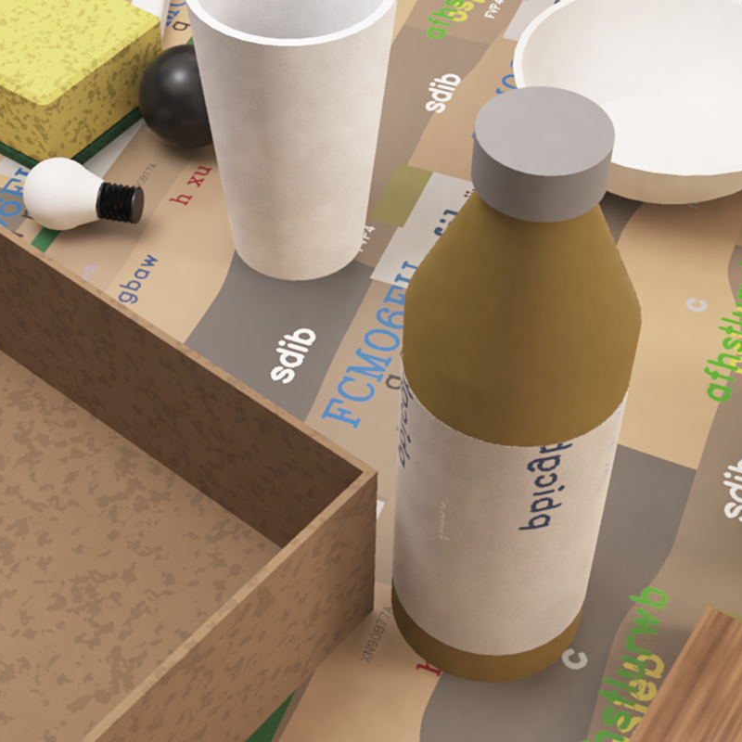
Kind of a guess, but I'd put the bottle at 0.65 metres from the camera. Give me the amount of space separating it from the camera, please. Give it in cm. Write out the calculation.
True size ≈ 5.4 cm
Endpoints: (402, 361), (624, 406)
Size in pixels = √((624 − 402)² + (406 − 361)²) = 227 px
Focal length ≈ 1550 px
Distance from the camera = focal length × true size ÷ size in pixels = 1550 × 5.4 ÷ 227 = 36.9 cm
